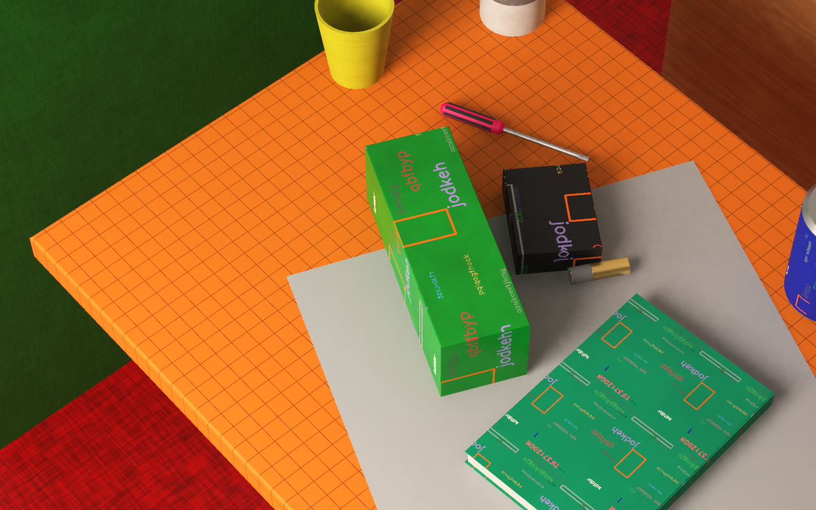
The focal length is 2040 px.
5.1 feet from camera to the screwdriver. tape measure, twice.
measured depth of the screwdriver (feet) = 5.1
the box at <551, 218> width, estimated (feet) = 0.2
